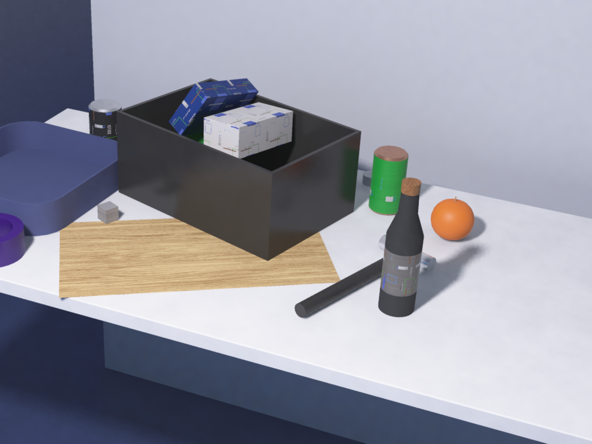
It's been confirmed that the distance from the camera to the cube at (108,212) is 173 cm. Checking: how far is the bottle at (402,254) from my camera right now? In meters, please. The distance between the lens and the bottle at (402,254) is 1.48 metres.
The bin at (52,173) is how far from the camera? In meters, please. The camera depth at the bin at (52,173) is 1.89 metres.
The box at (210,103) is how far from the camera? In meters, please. The box at (210,103) is at a depth of 1.76 metres.
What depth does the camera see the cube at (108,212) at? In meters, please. Seen from the camera, the cube at (108,212) lies at a depth of 1.73 metres.
